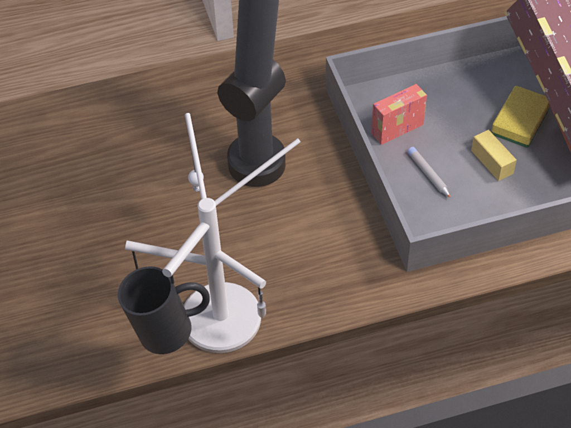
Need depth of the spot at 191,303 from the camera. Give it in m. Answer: 1.6m
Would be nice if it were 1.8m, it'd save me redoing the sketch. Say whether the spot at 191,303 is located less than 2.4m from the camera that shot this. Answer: Yep
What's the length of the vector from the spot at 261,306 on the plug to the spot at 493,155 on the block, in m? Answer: 0.5m
